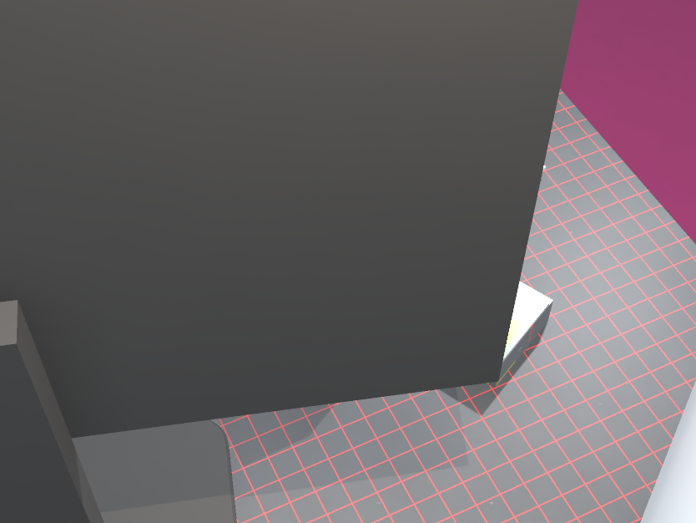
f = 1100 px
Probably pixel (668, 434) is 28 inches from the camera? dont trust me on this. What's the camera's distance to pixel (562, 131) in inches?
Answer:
~38.7 inches
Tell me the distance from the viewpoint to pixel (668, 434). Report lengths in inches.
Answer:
~31.1 inches
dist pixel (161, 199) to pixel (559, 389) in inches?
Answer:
~16.9 inches
